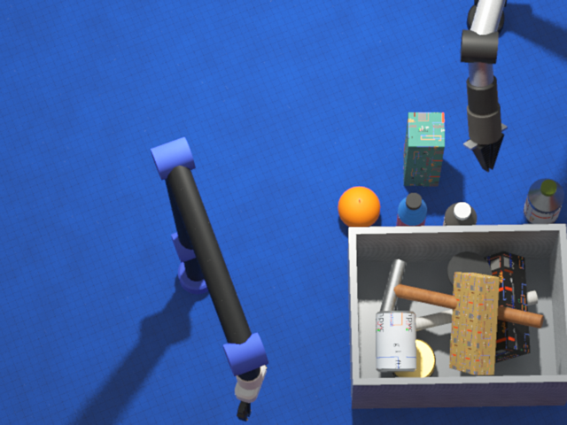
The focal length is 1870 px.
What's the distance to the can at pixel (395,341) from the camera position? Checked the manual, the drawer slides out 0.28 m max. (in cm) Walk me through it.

Real span ~ 11.1 cm
Opposite edges: (396, 311), (396, 372)
Span in pixels = 372 - 311 = 61 px
Depth = focal length * real span / span in pixels = 1870 * 11.1 / 61 = 340.3 cm
